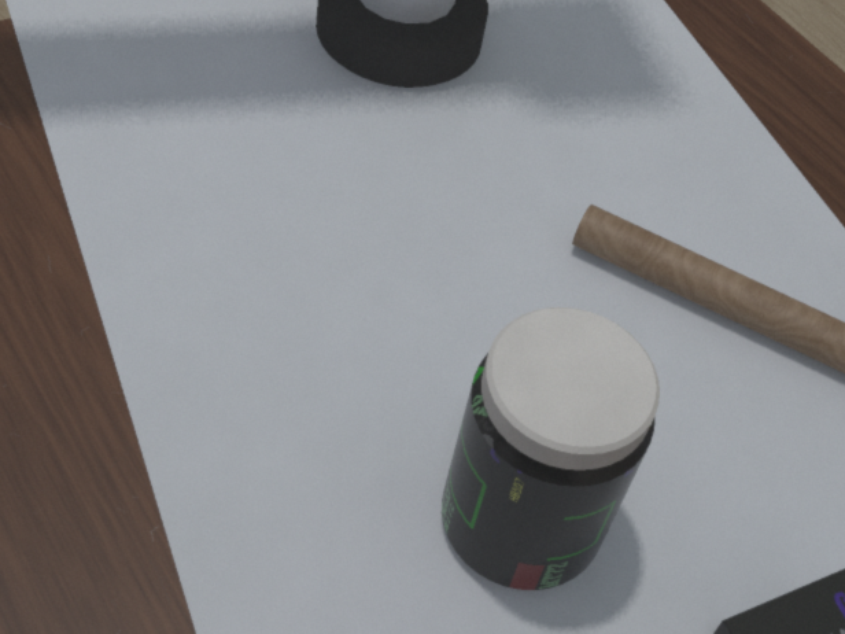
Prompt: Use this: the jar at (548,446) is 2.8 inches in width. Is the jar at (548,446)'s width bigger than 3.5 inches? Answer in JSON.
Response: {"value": false}

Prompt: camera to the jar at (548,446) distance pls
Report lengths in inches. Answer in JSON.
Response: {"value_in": 17.3}

